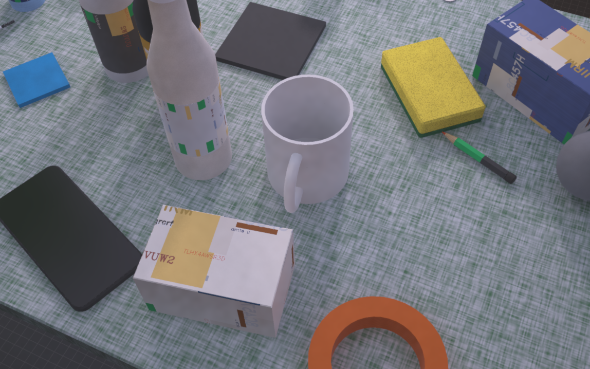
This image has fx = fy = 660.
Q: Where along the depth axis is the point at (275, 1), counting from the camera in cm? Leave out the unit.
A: 81.8
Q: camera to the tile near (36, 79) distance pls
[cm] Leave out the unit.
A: 74.5
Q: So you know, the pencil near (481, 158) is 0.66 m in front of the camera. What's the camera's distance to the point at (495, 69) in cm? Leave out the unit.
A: 69.9
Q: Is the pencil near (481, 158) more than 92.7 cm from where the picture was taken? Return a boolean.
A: false
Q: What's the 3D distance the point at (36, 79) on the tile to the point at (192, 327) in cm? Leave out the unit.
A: 35.6
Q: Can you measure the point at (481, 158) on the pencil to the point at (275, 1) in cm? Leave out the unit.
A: 33
